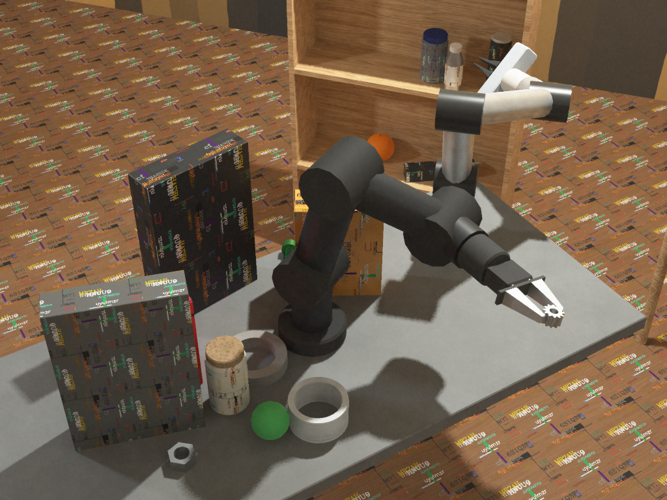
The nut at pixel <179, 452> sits 150 cm from the camera.
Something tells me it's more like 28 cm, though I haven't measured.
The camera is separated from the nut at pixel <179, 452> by 150 cm.
